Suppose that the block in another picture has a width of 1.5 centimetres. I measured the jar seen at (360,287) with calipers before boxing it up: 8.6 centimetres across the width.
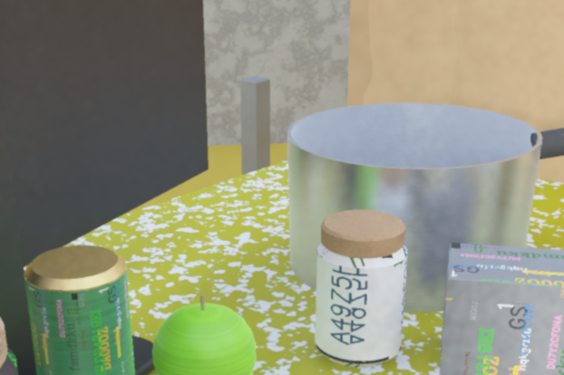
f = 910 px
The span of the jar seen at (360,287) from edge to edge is 8.6 centimetres.
